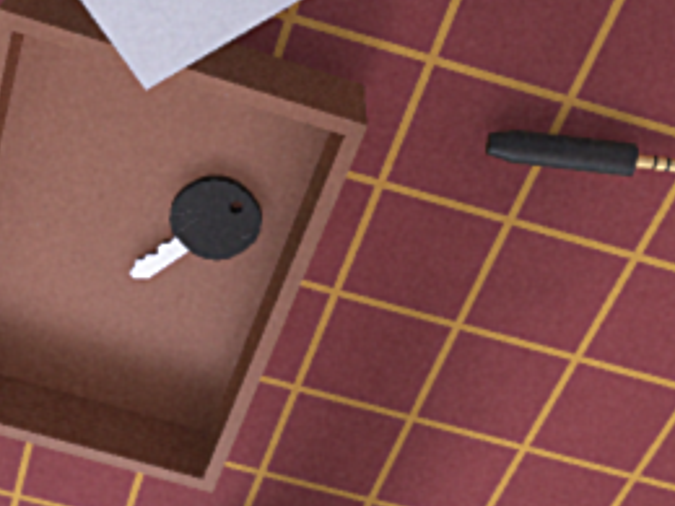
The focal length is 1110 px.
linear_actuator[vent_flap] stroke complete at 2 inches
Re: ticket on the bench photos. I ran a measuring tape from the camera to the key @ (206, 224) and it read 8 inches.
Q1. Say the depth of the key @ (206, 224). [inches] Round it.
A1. 8 inches

